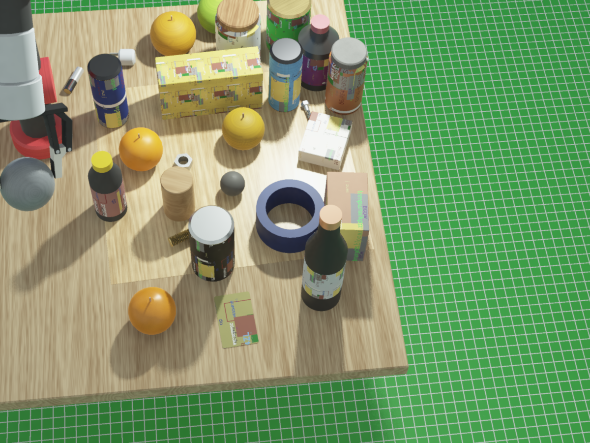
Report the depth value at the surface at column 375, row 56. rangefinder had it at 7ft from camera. 7ft, going by the figure you gave.
